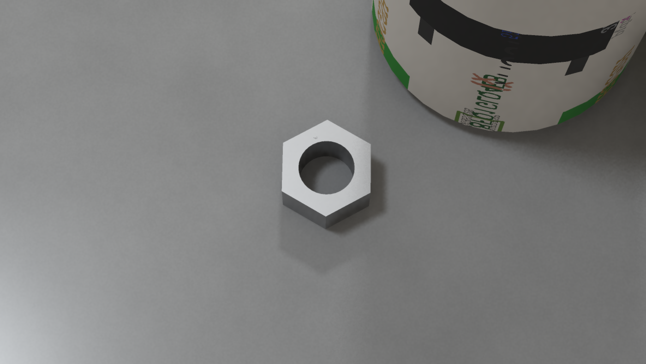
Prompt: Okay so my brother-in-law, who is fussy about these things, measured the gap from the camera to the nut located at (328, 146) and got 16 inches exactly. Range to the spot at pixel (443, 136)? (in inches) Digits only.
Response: 16.4

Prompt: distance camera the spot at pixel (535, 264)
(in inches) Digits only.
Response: 15.9

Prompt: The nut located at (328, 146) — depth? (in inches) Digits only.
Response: 16

